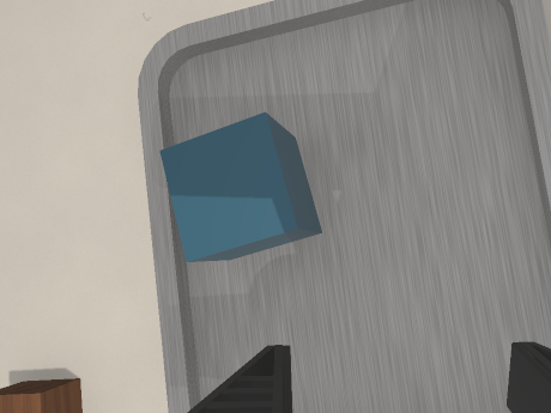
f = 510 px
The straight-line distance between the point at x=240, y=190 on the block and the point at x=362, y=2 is 6.4 cm.
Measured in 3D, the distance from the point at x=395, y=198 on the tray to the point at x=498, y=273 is 3.3 cm.
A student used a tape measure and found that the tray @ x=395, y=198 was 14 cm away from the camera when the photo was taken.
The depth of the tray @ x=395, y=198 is 14 cm.
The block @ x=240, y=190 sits 12.2 cm from the camera.
